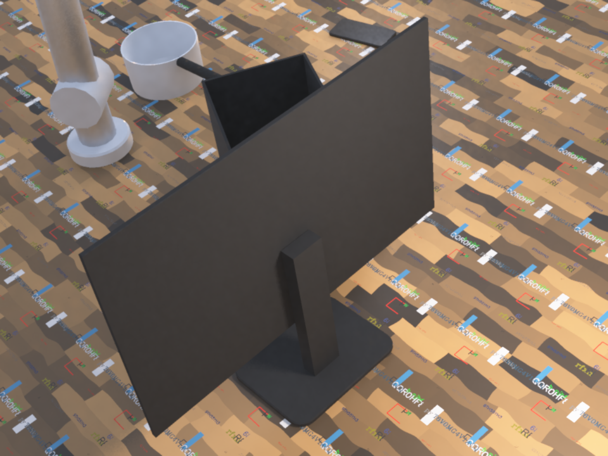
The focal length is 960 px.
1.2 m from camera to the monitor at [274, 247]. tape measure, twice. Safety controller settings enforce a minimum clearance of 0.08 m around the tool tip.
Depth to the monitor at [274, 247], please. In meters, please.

1.2

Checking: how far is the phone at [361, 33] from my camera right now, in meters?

1.98

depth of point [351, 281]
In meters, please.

1.5

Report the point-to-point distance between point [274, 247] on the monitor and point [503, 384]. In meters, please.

0.39

